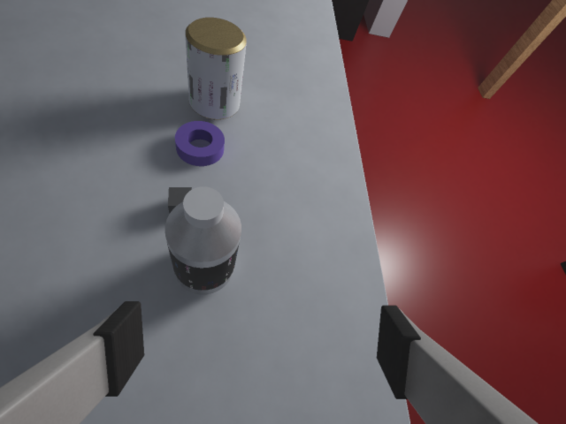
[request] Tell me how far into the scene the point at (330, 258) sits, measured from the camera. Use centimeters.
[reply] The camera sees the point at (330, 258) at a depth of 38.5 cm.
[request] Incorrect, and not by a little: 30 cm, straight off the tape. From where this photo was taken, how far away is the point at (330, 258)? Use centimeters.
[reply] The depth of the point at (330, 258) is 30 cm.
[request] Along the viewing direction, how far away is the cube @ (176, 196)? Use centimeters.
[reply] The z-distance from the camera to the cube @ (176, 196) is 27.9 cm.
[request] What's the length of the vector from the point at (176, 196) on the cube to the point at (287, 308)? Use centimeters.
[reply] A straight line from the point at (176, 196) on the cube to the point at (287, 308) would be 13.7 cm long.
